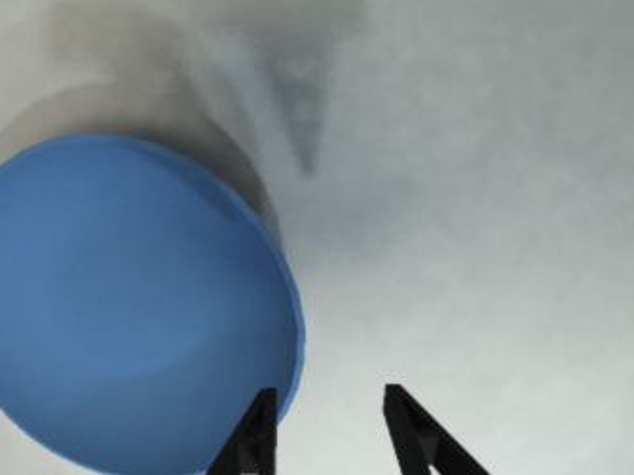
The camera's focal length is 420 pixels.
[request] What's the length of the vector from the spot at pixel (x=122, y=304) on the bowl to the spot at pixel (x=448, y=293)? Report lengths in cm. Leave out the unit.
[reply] 16.1
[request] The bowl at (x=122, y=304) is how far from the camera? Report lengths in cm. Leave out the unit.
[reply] 18.6
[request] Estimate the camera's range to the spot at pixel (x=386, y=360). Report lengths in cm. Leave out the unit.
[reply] 21
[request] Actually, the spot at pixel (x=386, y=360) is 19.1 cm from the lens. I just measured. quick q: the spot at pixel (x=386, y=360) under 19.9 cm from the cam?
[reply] yes
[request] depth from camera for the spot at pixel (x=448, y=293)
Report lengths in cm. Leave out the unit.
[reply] 18.4
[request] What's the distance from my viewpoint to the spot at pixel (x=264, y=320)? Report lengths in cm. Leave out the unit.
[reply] 16.2
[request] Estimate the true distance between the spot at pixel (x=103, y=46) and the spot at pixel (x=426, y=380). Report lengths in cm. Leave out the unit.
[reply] 21.1
